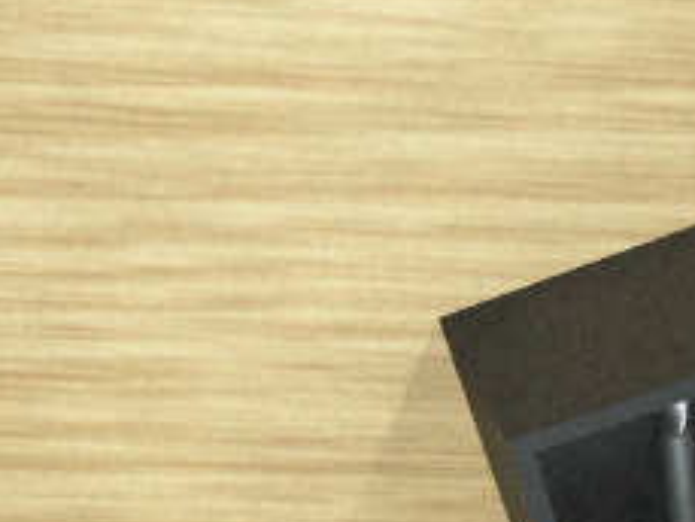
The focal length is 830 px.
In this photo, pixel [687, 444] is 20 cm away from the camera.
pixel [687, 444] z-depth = 20 cm.
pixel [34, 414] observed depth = 19 cm.
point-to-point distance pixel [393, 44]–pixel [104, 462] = 12 cm.
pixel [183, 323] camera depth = 19 cm.
